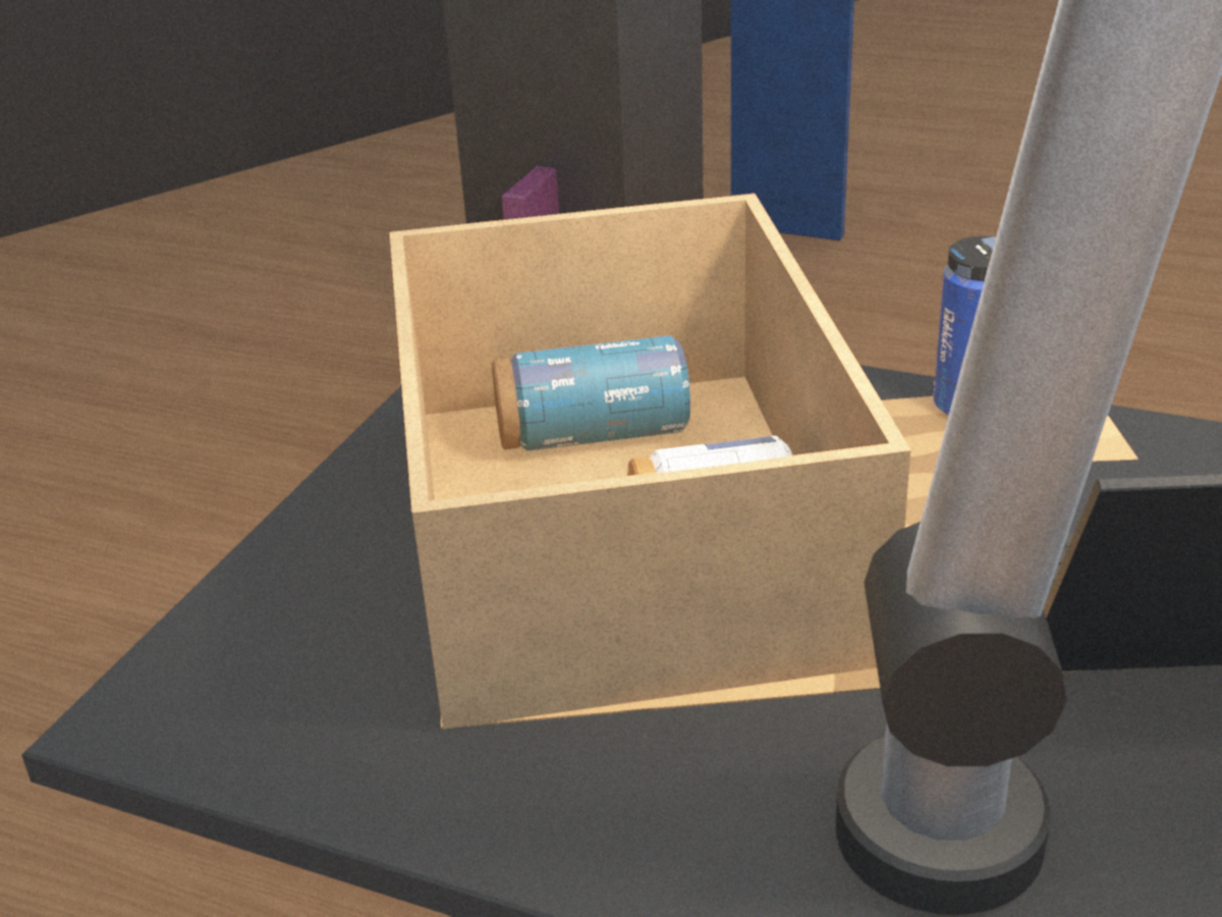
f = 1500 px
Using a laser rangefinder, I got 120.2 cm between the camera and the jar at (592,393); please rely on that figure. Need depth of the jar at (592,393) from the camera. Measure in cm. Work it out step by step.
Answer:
Distance = 120.2 cm (as stated)
So the depth is 120.2 cm.
